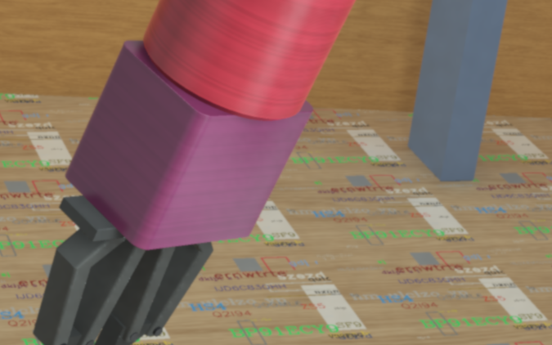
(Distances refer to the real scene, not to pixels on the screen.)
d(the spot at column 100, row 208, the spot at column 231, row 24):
4 inches
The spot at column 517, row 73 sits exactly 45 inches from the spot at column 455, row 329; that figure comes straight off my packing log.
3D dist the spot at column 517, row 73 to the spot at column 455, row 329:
45 inches
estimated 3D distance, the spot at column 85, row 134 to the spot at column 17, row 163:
118 inches
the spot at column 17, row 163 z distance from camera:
145 inches
